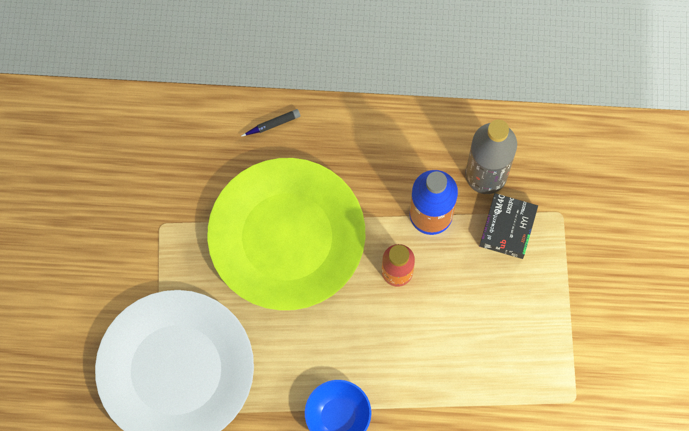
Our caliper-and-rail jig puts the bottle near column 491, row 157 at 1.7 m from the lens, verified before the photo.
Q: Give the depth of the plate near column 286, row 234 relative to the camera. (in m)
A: It's 1.8 m away.
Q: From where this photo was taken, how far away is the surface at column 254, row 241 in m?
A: The depth is 1.8 m.
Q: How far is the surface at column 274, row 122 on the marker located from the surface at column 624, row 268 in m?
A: 0.46 m
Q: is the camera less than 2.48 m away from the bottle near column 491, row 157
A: Yes
